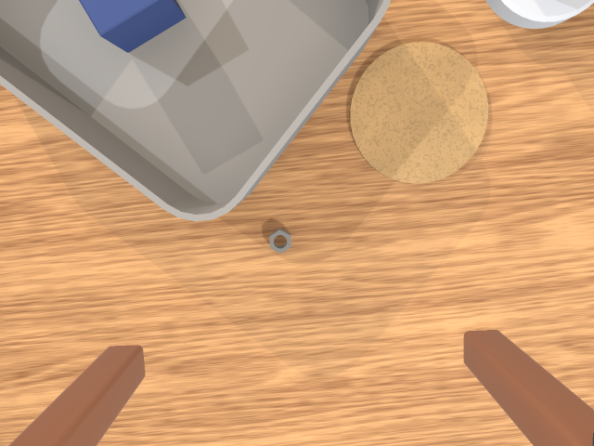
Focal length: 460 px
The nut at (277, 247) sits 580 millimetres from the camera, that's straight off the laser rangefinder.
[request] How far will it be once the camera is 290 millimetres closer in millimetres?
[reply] That would be 290 millimetres.
